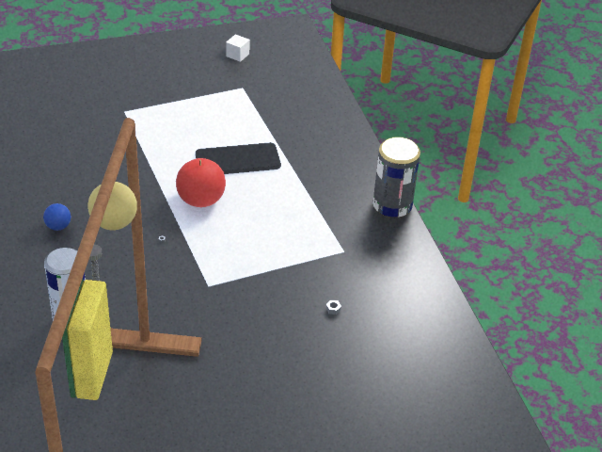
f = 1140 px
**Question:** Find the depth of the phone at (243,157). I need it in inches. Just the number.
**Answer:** 77.1

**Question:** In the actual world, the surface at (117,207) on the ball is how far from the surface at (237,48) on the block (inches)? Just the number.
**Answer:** 36.7

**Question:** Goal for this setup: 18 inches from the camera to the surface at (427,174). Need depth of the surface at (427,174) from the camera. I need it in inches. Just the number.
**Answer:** 116.5

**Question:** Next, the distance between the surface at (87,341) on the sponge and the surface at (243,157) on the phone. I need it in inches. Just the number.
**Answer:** 33.5

